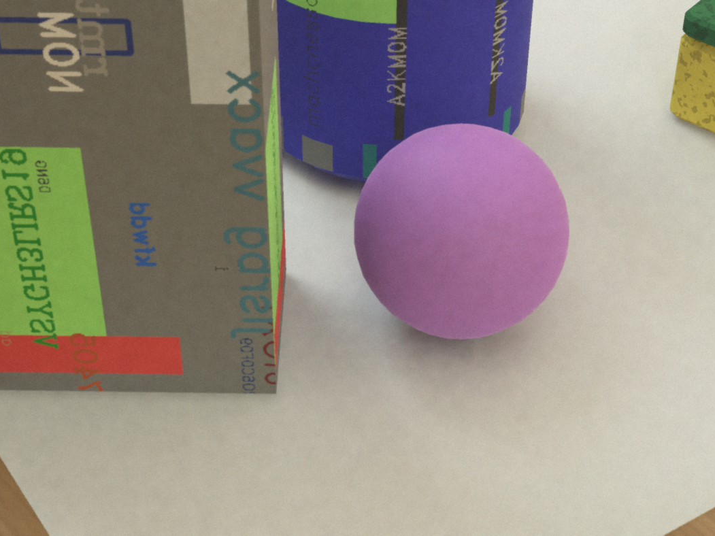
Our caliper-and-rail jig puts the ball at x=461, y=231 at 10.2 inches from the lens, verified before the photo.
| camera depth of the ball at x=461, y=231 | 10.2 inches |
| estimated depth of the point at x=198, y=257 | 10 inches |
